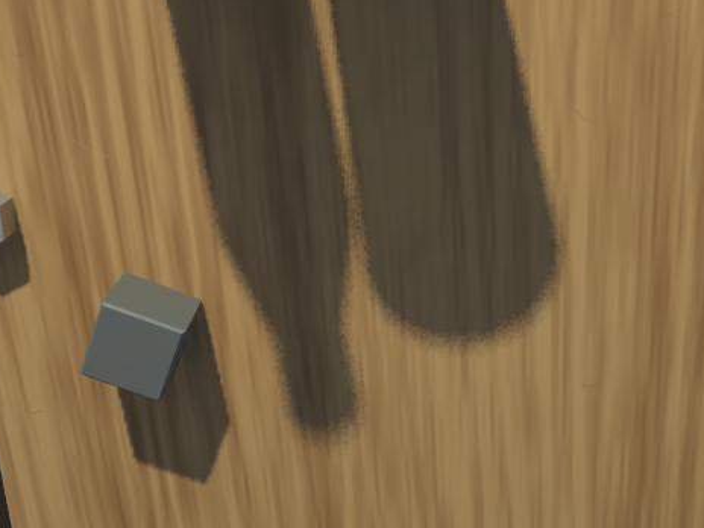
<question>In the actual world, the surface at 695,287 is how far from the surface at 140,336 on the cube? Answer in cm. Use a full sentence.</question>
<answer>A straight line from the surface at 140,336 on the cube to the surface at 695,287 would be 23.8 centimetres long.</answer>
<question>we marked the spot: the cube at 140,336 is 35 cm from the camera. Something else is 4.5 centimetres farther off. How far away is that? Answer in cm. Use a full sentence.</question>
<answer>Going by the figure you gave, it's 39.5 centimetres.</answer>
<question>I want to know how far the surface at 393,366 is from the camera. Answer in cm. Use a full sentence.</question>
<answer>The distance from the camera to the surface at 393,366 is 38.8 centimetres.</answer>
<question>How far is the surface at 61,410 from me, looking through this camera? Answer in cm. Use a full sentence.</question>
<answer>The surface at 61,410 sits 40.3 centimetres from the camera.</answer>
